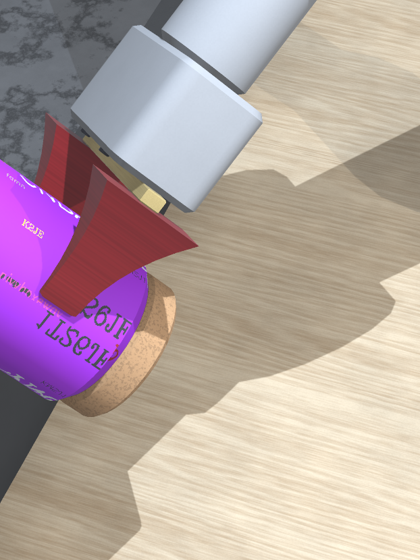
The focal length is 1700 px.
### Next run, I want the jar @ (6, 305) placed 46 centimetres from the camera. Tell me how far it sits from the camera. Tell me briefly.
The depth of the jar @ (6, 305) is 64.9 centimetres.

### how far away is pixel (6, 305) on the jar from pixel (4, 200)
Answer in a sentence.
The distance from pixel (6, 305) on the jar to pixel (4, 200) is 4 centimetres.

